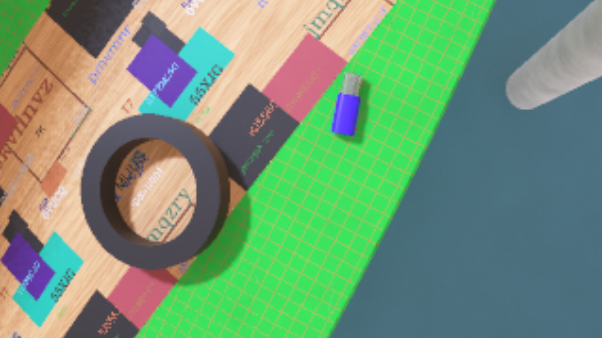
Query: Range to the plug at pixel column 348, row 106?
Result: About 37.8 centimeters
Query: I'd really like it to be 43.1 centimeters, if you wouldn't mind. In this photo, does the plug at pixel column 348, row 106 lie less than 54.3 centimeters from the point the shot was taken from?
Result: Yes
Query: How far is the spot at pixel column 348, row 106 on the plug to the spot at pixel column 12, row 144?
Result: About 28.1 centimeters
